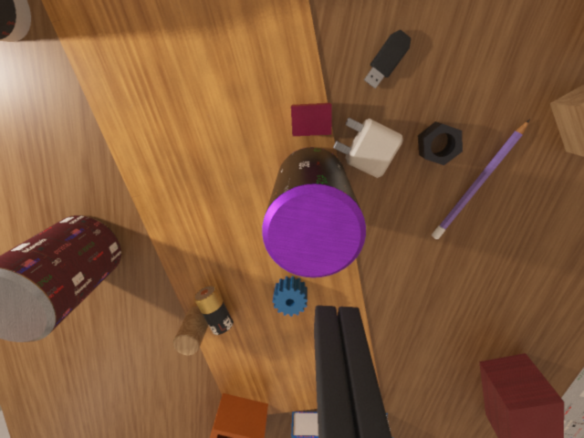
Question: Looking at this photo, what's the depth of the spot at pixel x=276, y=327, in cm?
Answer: The camera sees the spot at pixel x=276, y=327 at a depth of 38.8 cm.

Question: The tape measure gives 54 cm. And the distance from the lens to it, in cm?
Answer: The distance between the lens and the spot at pixel x=276, y=327 is 54 cm.

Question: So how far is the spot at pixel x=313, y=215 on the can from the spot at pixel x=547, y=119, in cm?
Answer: A straight line from the spot at pixel x=313, y=215 on the can to the spot at pixel x=547, y=119 would be 34.2 cm long.

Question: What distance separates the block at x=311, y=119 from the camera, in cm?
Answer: Relative to the camera, the block at x=311, y=119 sits at a depth of 37.7 cm.

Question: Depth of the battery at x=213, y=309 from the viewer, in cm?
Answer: The battery at x=213, y=309 sits 48.8 cm from the camera.

